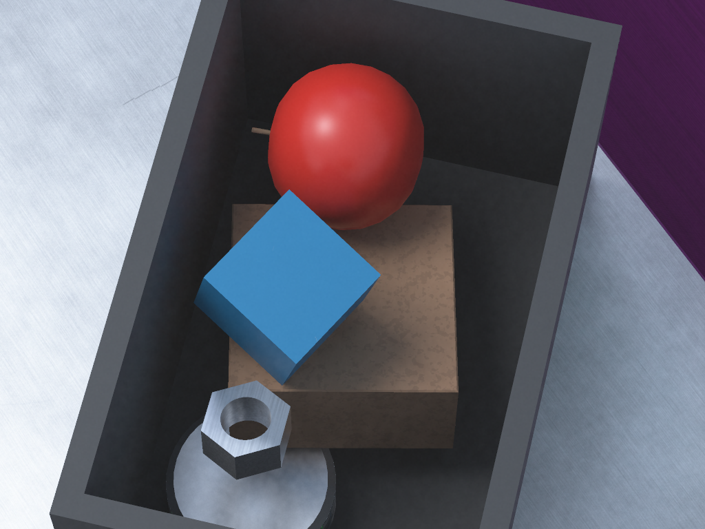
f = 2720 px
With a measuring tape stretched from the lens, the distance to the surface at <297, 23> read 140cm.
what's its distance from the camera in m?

1.4 meters

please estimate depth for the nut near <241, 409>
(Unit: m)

1.35 meters

